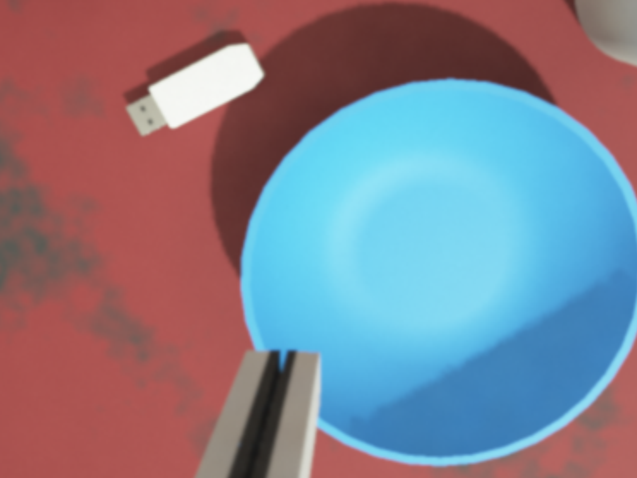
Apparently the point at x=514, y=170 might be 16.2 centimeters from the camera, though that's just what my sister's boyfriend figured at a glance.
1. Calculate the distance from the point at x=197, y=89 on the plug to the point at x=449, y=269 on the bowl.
11.8 centimeters
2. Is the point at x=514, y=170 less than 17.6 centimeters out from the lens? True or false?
false
